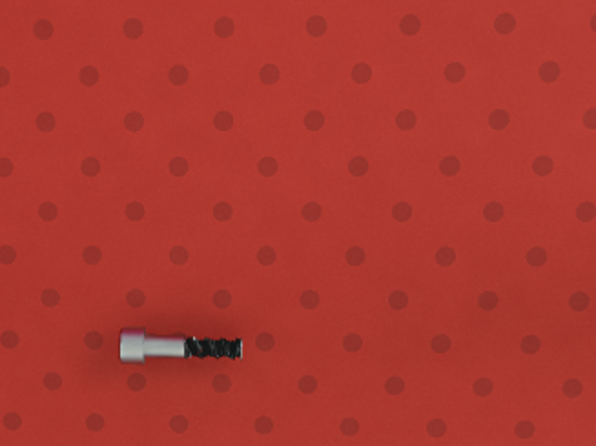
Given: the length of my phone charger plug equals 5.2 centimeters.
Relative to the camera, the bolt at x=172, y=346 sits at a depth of 32.1 centimeters.
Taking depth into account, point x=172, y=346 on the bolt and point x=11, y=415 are 7.8 centimeters apart.
